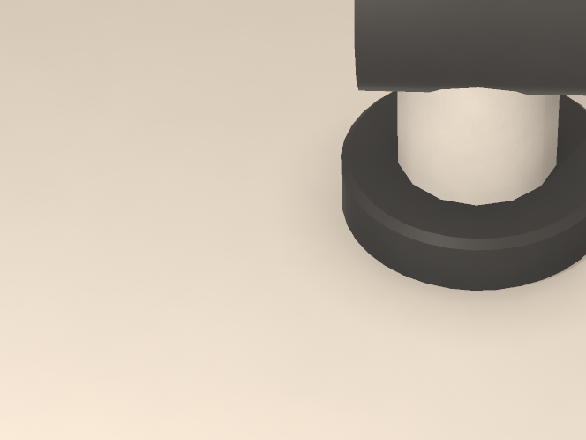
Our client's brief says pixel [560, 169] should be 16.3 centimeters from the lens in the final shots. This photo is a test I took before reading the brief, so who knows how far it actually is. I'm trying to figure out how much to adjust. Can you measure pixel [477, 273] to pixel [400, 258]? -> Approx. 4 centimeters.
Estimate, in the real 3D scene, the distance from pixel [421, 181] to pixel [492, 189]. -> Approx. 3.7 centimeters.
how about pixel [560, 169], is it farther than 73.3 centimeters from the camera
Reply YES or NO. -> YES.
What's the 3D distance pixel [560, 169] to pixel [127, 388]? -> Approx. 24.7 centimeters.
